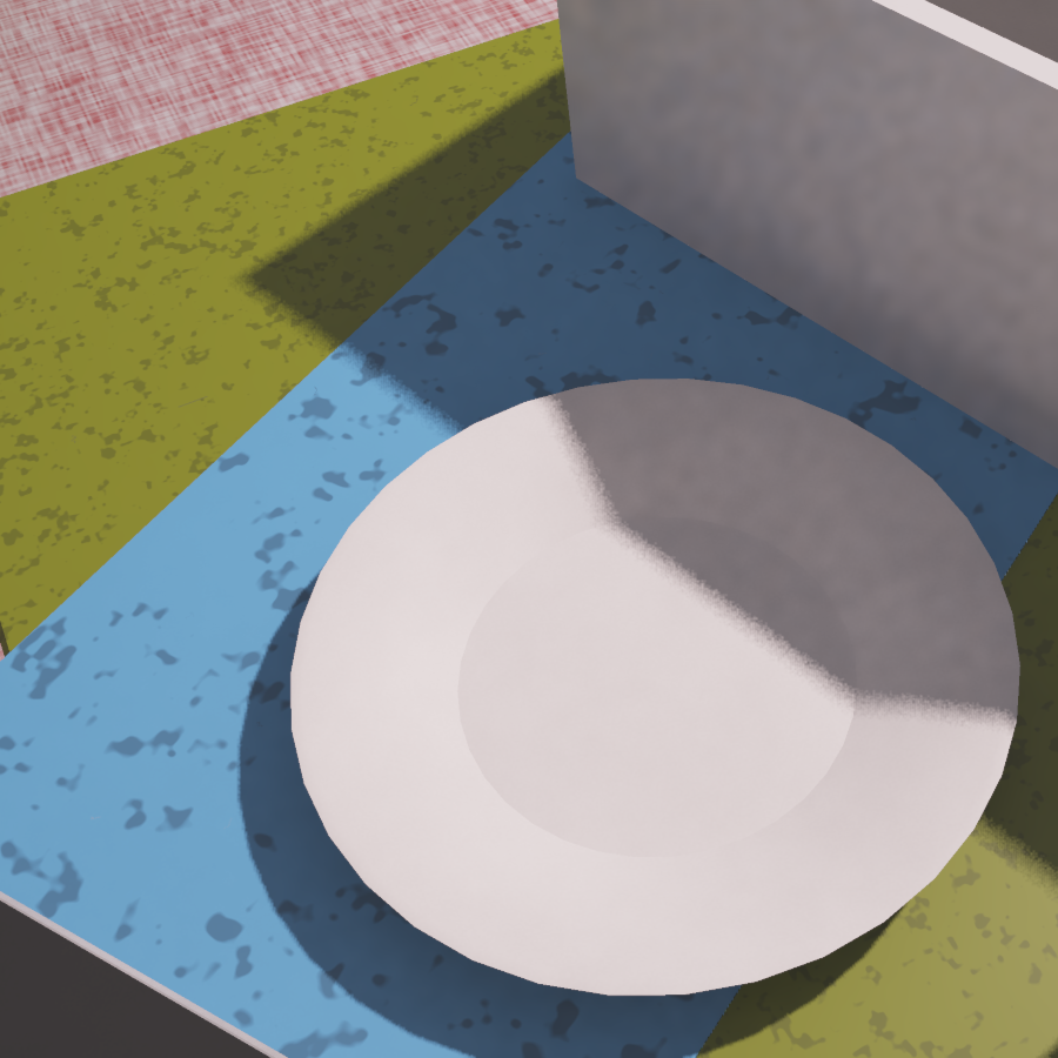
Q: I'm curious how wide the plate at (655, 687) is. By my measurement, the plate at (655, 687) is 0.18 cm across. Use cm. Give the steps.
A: 0.18 cm can't be right, so I'll go by the picture.
Distance ≈ 38.2 cm
Endpoints: (292, 694), (1018, 679)
Size in the image = sqrt((1018 - 292)^2 + (694 - 679)^2) = 726 px
Focal length ≈ 1550 px
True size = distance * size in the image / focal length = 38.2 * 726 / 1550 = 17.9 cm
